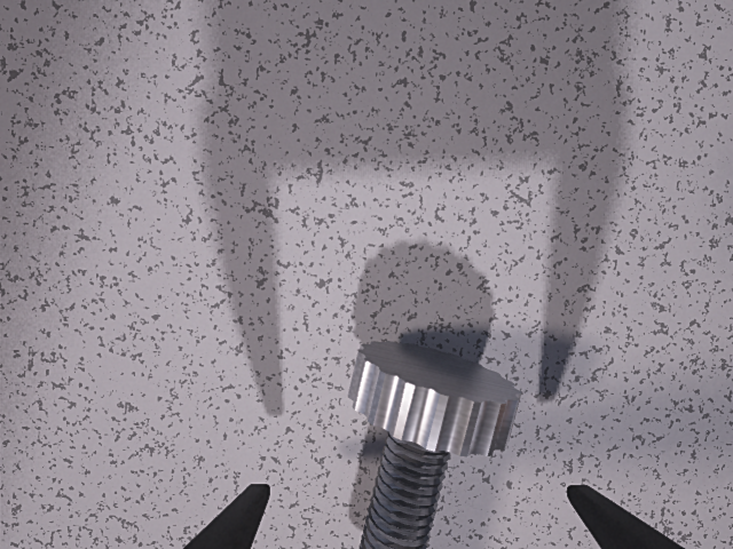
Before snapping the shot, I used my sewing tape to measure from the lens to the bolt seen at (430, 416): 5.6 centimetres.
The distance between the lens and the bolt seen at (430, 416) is 5.6 centimetres.
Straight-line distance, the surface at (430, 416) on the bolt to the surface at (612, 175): 6.1 centimetres.
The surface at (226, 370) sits 8.2 centimetres from the camera.
